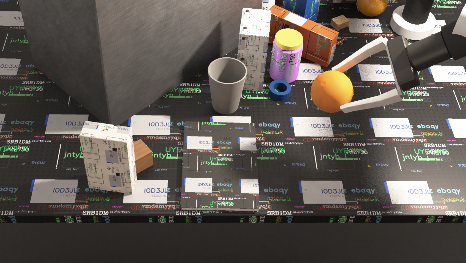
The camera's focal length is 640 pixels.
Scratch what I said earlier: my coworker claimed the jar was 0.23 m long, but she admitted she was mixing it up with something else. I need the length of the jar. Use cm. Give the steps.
Depth ≈ 149.2 cm
Edges: (281, 80), (290, 28)
Apparent span = √((290 − 281)² + (80 − 28)²) = 53 px
Actual span = depth × apparent span / focal length = 149.2 × 53 / 640 = 12.4 cm
